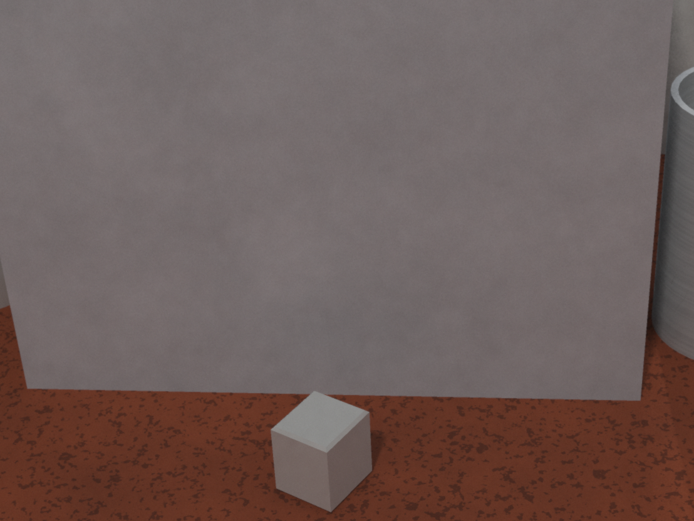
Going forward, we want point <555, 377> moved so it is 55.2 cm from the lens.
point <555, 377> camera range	56.6 cm
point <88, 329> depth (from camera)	57.5 cm
